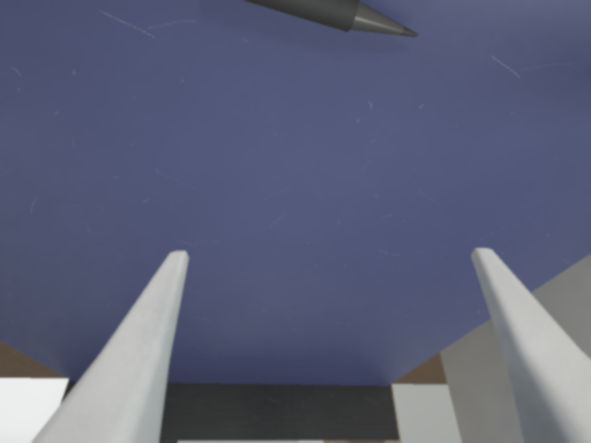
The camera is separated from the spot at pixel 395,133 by 29.3 cm.
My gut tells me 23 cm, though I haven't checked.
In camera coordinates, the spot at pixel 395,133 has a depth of 29.3 cm.
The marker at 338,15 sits 20 cm from the camera.
